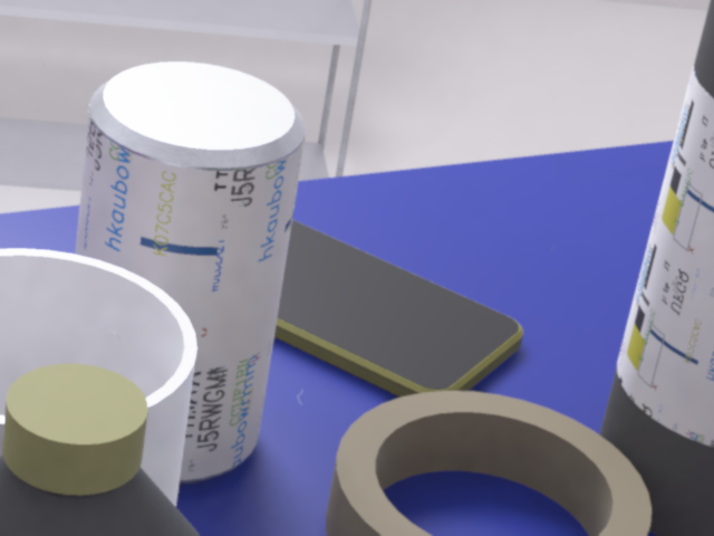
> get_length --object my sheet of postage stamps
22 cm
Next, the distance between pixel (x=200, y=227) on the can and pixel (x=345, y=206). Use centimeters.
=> roughly 23.7 cm
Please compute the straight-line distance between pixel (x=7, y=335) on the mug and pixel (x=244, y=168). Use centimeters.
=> Close to 8.8 cm.
